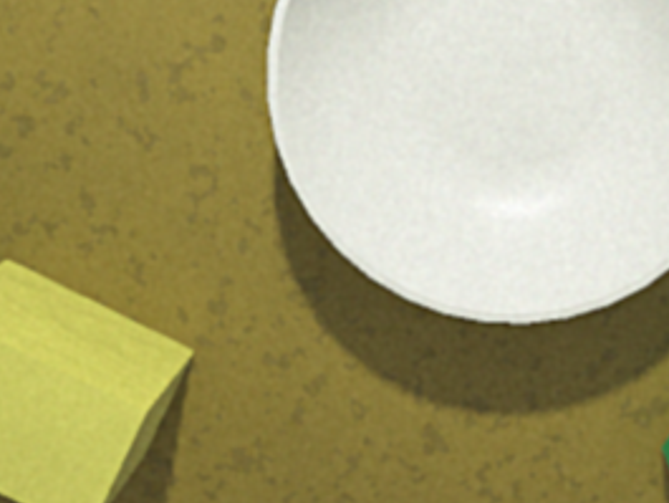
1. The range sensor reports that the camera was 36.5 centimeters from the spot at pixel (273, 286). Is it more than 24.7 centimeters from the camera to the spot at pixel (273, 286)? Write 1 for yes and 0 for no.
1
